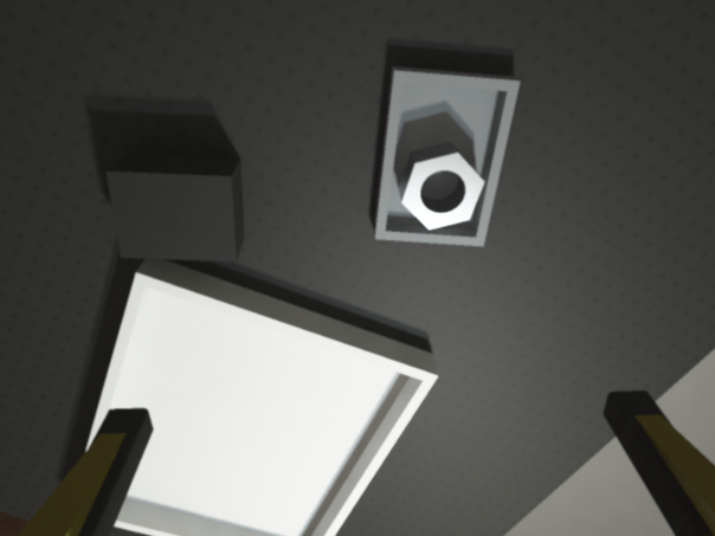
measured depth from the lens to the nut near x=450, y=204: 306 mm
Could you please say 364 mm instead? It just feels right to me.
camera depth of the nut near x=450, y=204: 306 mm
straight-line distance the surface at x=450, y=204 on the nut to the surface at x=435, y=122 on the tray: 45 mm
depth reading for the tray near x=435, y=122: 296 mm
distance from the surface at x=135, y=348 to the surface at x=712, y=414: 1377 mm
